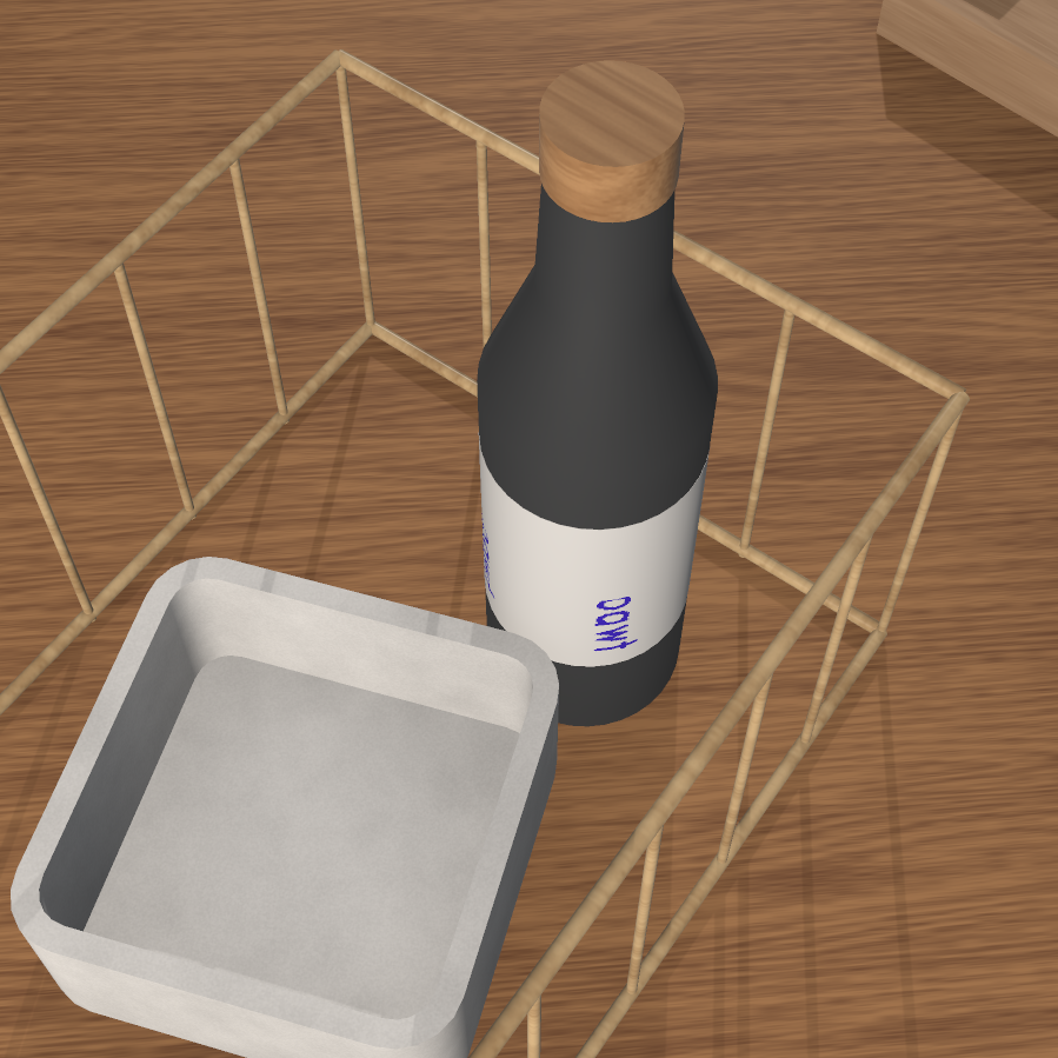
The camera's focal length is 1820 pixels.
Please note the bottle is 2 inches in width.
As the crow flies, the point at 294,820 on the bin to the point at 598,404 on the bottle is 6 inches.
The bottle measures 2 inches across.
